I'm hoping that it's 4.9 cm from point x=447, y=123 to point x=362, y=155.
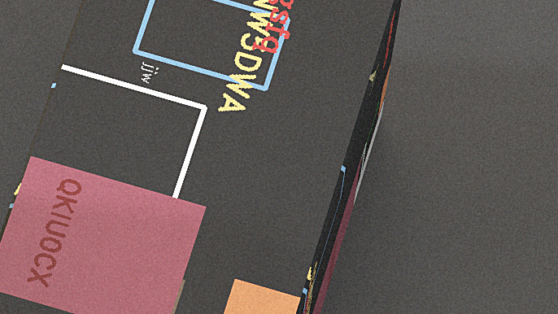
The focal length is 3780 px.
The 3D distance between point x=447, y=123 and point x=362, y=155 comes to 4 cm.
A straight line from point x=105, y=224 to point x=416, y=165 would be 11.2 cm long.
